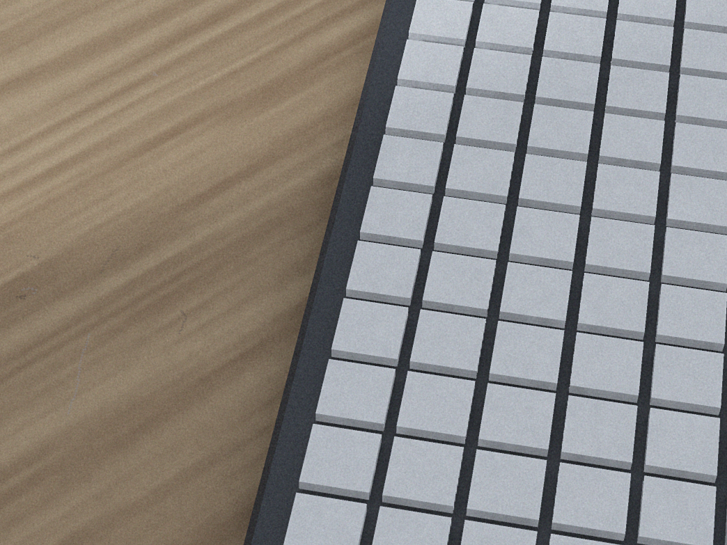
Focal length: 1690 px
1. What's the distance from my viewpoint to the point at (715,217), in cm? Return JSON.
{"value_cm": 43}
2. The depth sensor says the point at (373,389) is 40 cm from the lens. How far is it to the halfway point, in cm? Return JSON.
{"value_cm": 20}
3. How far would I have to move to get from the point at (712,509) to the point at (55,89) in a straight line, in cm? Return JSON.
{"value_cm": 23}
